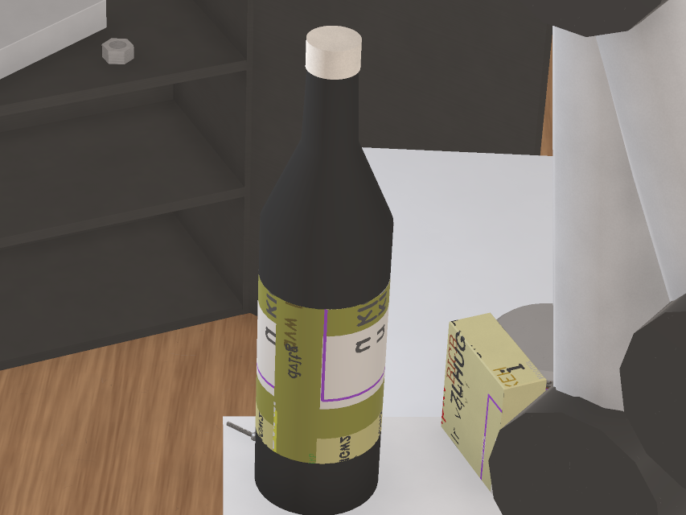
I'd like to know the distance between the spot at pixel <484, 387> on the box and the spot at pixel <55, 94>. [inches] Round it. 50 in or so.
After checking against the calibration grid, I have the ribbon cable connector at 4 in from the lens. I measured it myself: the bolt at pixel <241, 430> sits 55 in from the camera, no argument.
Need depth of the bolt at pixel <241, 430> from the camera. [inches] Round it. Depth: 55 in.
